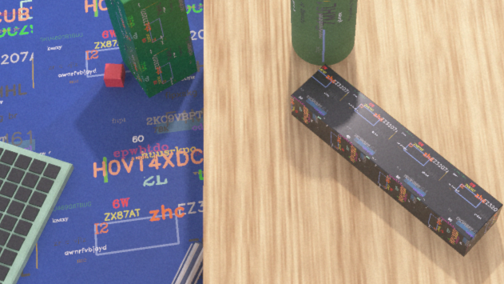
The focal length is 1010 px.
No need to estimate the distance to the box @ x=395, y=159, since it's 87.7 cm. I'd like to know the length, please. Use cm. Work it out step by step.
Depth = 87.7 cm, as given
Edge pixels: (304, 82), (485, 232)
Span in pixels = √((485 - 304)² + (232 - 82)²) = 235 px
True span = depth × span in pixels / focal length = 87.7 × 235 / 1010 = 20.4 cm
